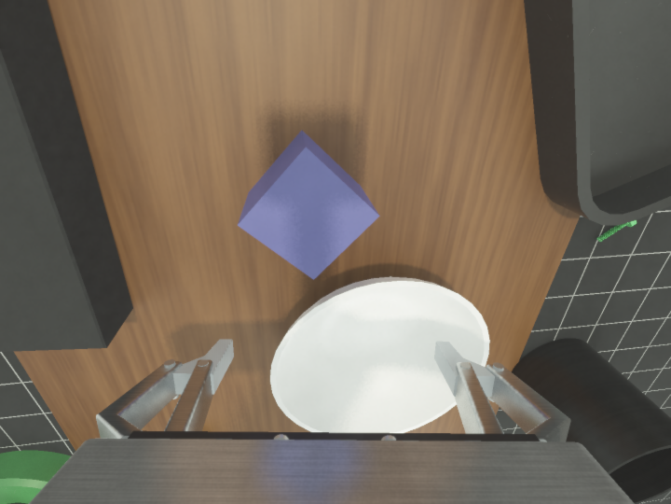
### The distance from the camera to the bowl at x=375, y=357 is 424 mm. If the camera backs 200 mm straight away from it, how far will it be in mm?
624 mm

